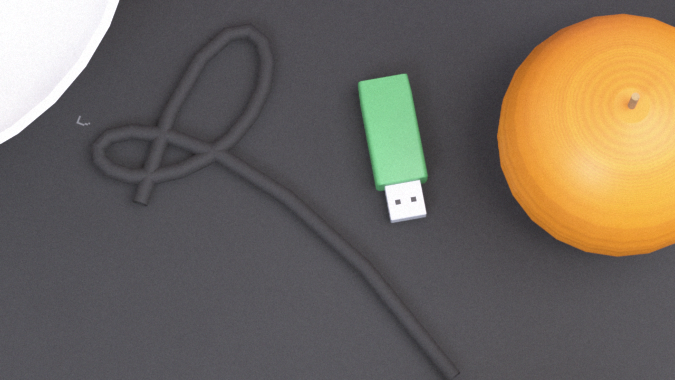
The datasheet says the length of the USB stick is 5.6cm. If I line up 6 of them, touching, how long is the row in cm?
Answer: 33.6cm
